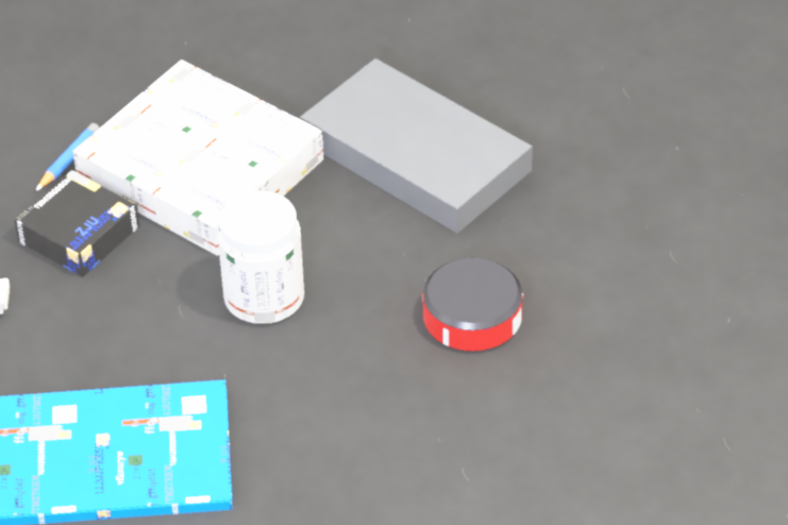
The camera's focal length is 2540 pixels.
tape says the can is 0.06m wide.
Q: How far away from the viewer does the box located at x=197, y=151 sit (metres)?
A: It's 1.66m away.
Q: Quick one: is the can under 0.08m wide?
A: Yep
